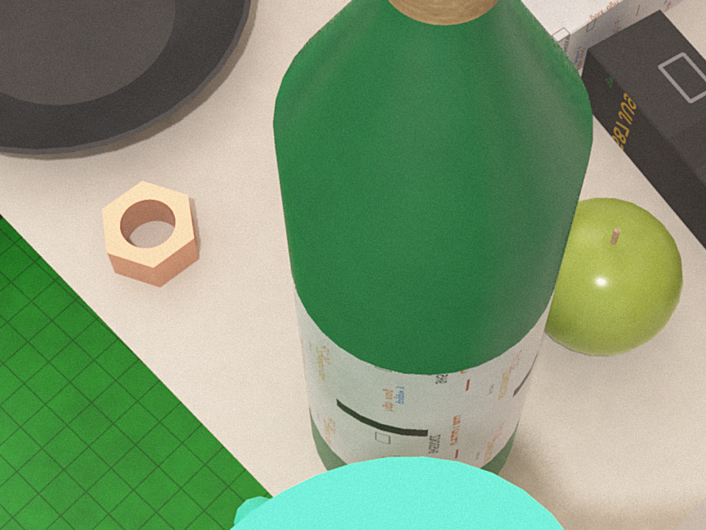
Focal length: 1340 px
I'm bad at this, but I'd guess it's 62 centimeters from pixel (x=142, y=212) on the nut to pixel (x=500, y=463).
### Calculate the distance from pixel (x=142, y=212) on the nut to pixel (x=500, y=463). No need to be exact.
20 centimeters

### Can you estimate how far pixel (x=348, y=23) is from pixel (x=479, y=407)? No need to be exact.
17 centimeters

